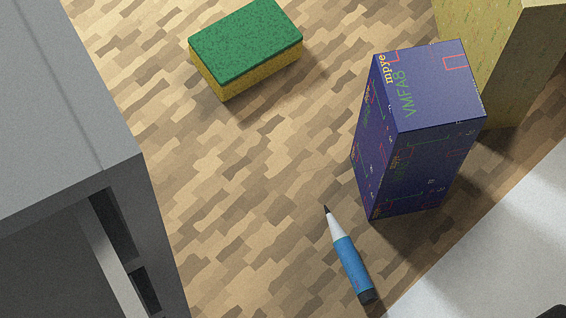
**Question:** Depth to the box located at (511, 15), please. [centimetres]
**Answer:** 69.4

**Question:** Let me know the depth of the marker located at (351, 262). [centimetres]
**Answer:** 79.3

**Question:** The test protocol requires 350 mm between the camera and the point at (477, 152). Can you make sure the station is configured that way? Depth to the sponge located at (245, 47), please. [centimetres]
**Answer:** 85.7

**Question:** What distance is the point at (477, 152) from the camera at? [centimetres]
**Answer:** 86

